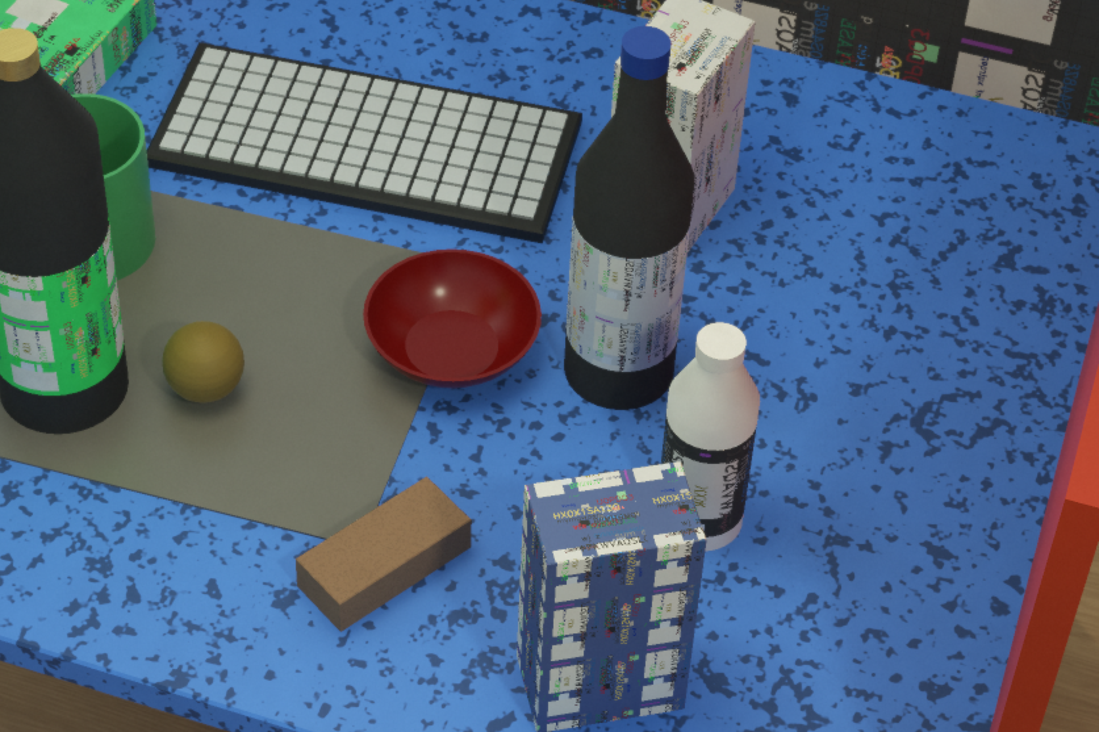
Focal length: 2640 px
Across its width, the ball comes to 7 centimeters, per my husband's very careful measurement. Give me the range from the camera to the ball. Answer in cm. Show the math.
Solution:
True size ≈ 7.0 cm, as given
Edges: (162, 361), (243, 361)
Apparent size = 243 − 162 = 81 px
Depth = focal length × true size / apparent size = 2640 × 7.0 / 81 = 228.1 cm
